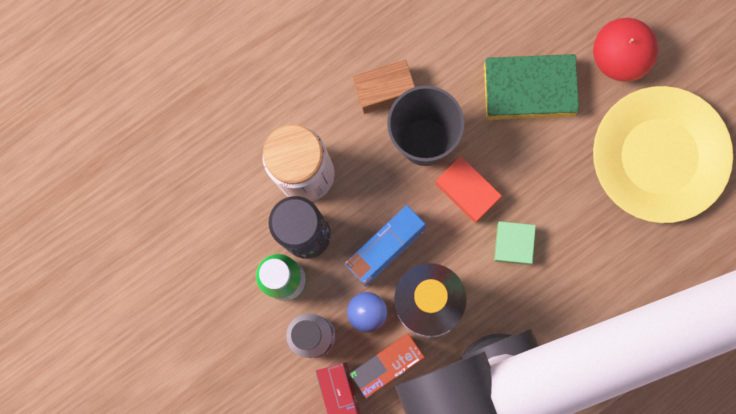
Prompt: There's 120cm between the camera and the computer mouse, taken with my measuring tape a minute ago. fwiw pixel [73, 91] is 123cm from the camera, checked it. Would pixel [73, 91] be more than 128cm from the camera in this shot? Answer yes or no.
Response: No.

